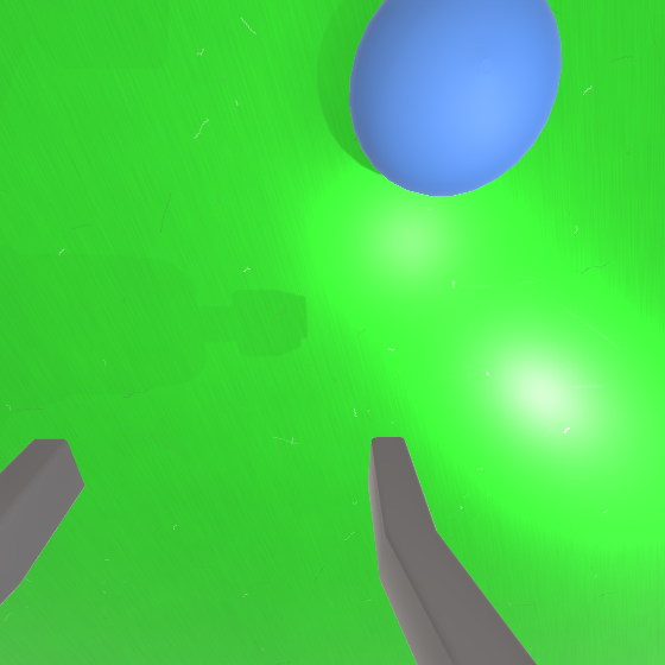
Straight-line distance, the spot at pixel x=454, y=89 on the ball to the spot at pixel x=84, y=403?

~220 millimetres

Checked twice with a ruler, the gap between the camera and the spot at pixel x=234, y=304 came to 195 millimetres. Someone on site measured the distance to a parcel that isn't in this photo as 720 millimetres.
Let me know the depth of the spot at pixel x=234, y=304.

195 millimetres

